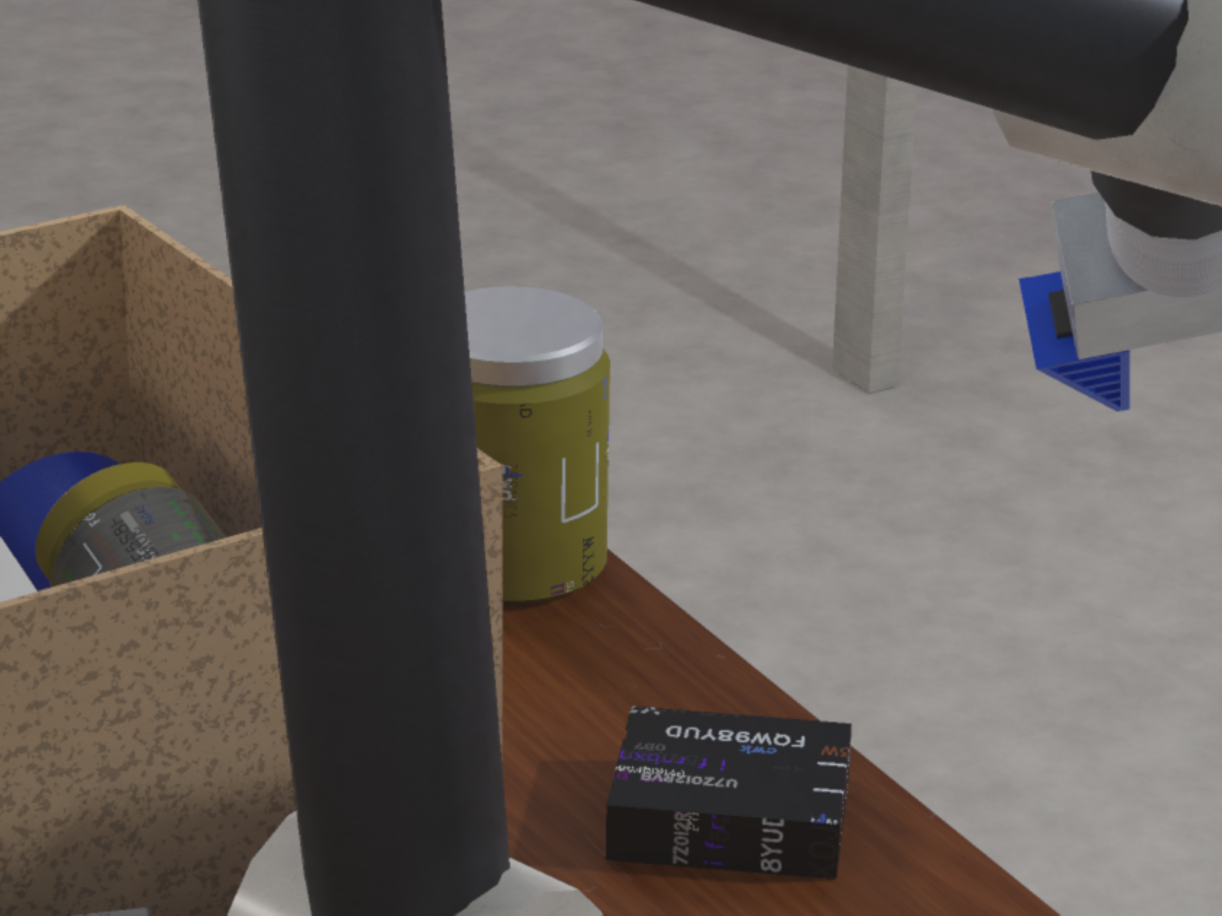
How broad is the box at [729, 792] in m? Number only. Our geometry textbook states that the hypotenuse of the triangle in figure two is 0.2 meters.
0.09
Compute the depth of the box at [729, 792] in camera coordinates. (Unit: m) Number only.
1.21
